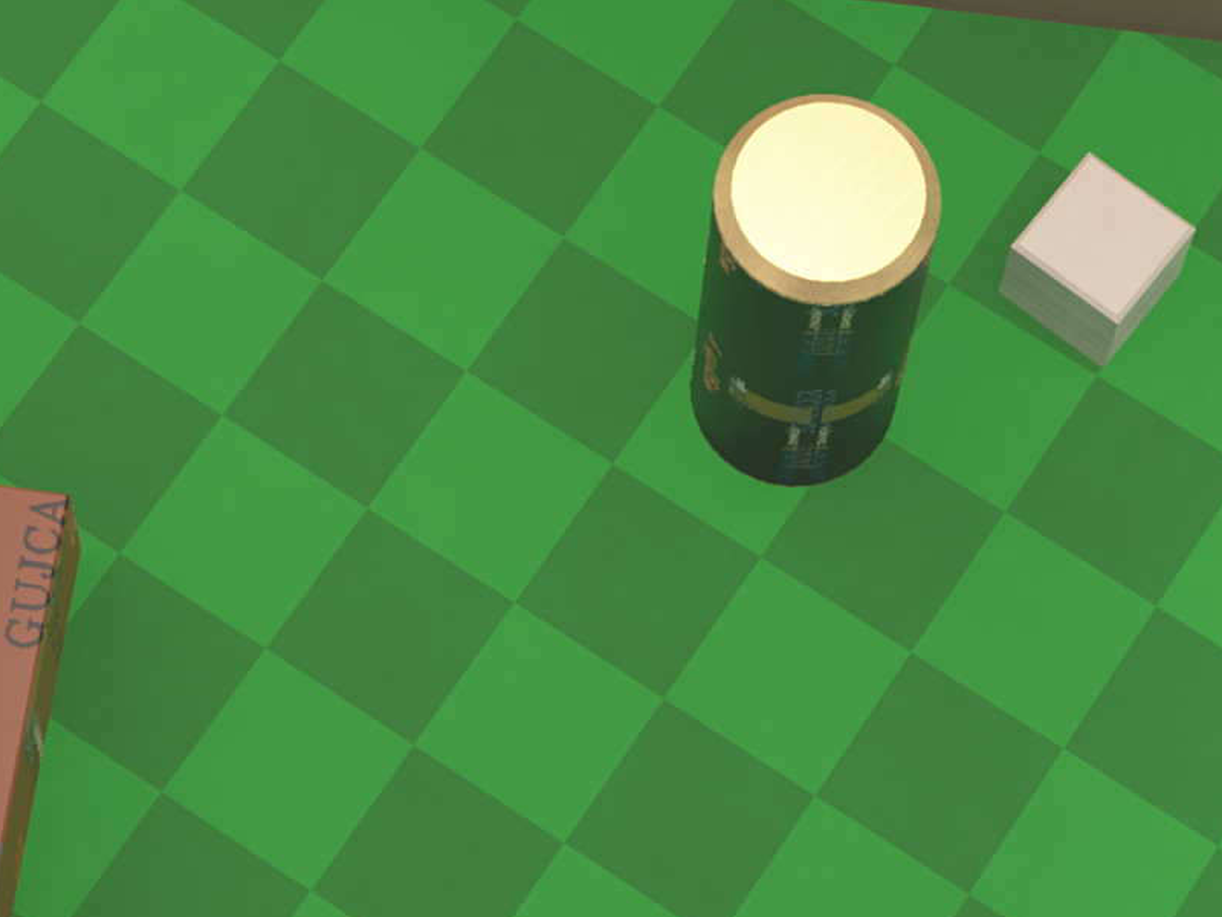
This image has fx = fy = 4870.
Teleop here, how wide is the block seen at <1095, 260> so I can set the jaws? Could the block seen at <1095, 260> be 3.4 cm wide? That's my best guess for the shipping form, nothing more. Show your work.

Depth ≈ 123.9 cm
Edge pixels: (1035, 215), (1155, 303)
Span in pixels = √((1155 - 1035)² + (303 - 215)²) = 149 px
Actual span = depth × span in pixels / focal length = 123.9 × 149 / 4870 = 3.8 cm
